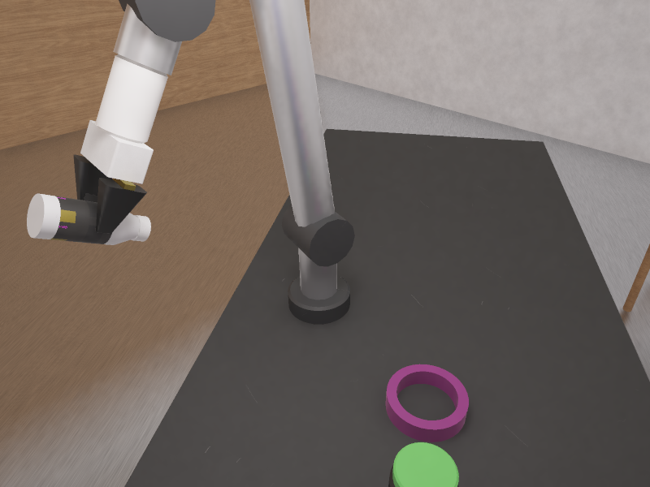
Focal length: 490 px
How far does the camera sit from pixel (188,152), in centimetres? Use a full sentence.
Measured from the camera, pixel (188,152) is 296.2 cm away.
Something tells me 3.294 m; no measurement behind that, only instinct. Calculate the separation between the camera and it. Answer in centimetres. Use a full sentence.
Along the camera's viewing axis, pixel (188,152) is 296.2 cm out.
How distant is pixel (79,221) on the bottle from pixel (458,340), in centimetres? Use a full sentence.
The vector from pixel (79,221) on the bottle to pixel (458,340) has a length of 52.7 cm.
